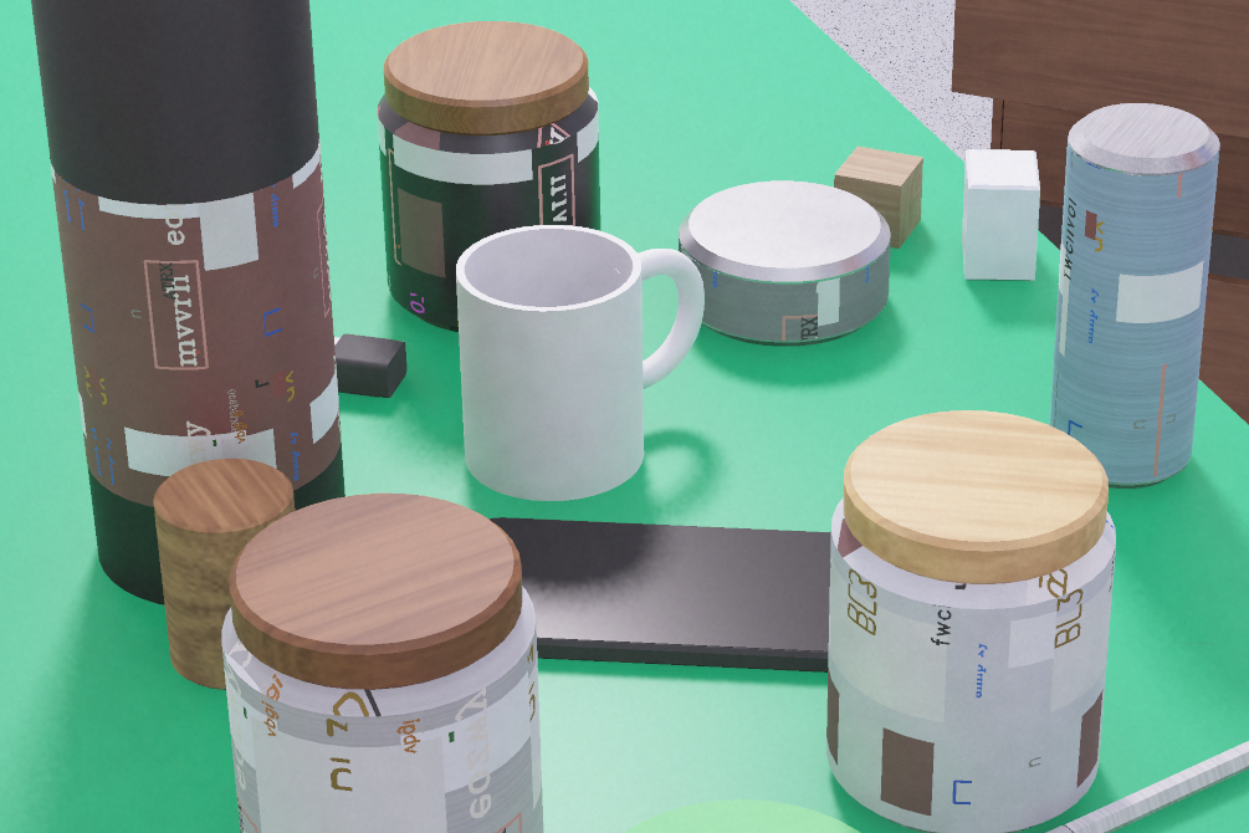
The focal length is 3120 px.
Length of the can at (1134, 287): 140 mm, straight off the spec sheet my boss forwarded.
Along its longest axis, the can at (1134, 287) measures 140 mm.
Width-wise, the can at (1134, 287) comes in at 52 mm.
